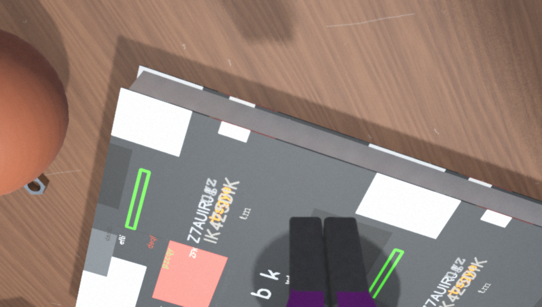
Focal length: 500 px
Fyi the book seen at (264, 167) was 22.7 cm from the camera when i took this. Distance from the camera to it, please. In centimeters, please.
22.7 centimetres.
